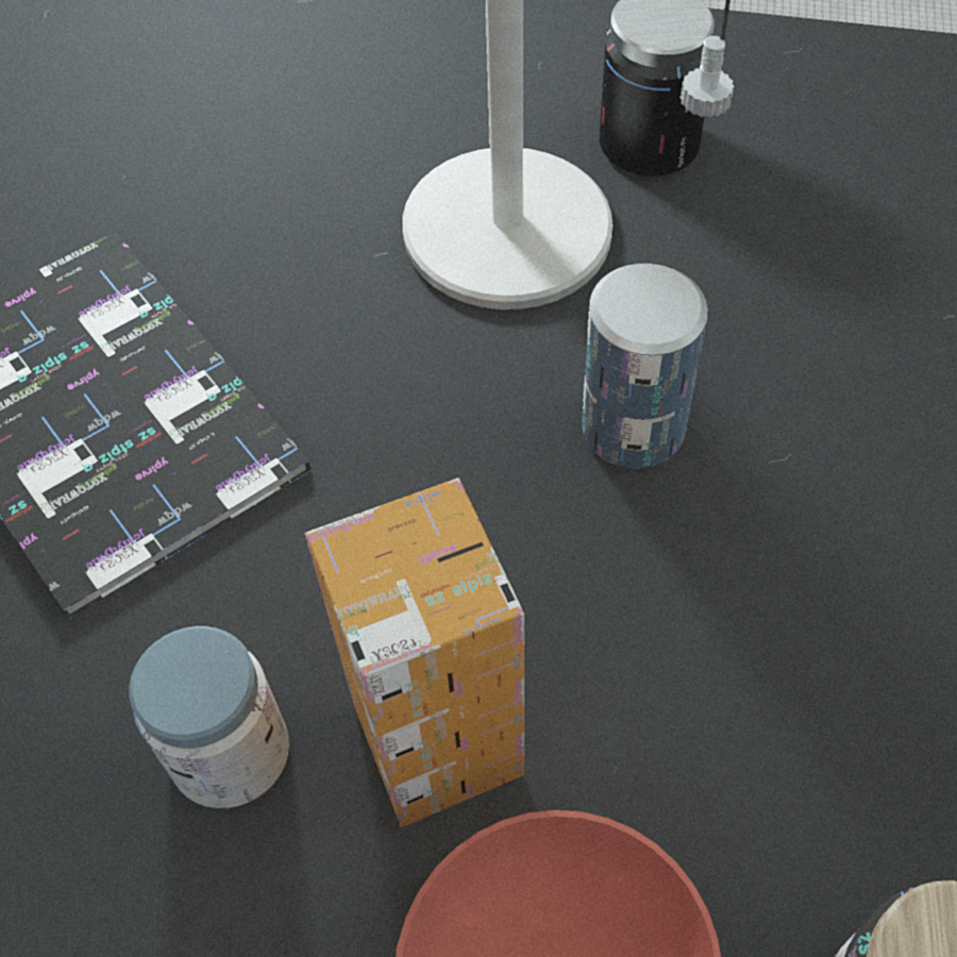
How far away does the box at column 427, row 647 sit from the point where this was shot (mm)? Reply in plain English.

Seen from the camera, the box at column 427, row 647 lies at a depth of 512 millimetres.

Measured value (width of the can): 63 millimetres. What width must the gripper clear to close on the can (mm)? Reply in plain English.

The can measures 63 millimetres across.

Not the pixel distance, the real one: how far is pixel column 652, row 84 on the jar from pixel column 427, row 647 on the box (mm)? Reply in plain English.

The 3D distance between pixel column 652, row 84 on the jar and pixel column 427, row 647 on the box comes to 491 millimetres.

